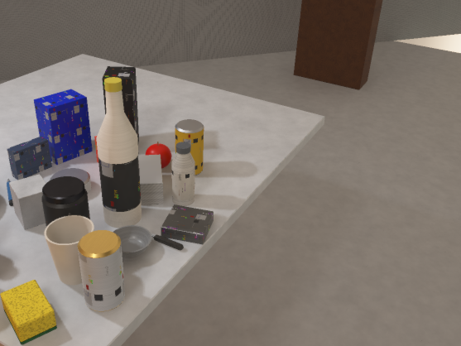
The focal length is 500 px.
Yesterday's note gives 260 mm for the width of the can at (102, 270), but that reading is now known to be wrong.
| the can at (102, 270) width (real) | 63 mm. |
